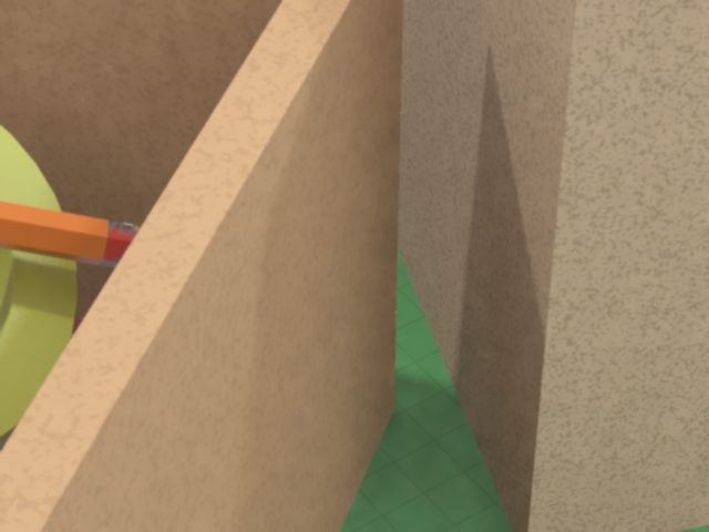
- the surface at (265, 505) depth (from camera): 485 millimeters
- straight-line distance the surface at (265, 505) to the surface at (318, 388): 37 millimeters
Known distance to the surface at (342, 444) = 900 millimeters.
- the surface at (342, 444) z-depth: 900 millimeters
